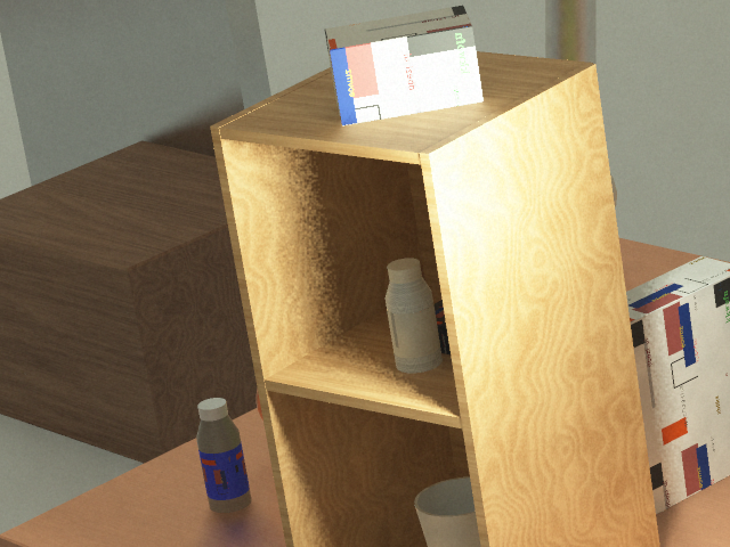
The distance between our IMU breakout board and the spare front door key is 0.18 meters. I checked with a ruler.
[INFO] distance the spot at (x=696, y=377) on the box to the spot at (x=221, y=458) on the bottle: 0.5 meters.
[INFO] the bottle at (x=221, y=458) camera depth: 3.3 meters.
